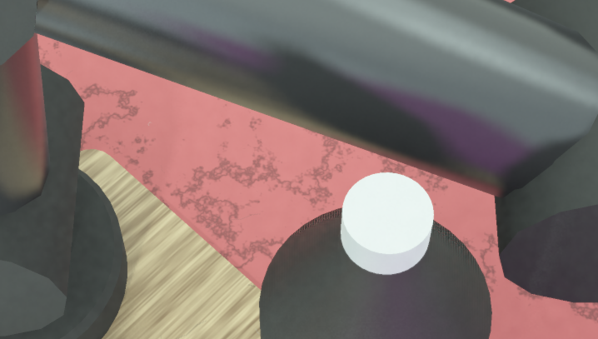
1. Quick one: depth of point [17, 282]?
about 648 mm
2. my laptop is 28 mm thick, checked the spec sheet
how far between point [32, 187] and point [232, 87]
about 168 mm
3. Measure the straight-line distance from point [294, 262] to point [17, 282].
about 198 mm
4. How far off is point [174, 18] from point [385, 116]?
about 94 mm
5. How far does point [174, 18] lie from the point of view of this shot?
about 485 mm
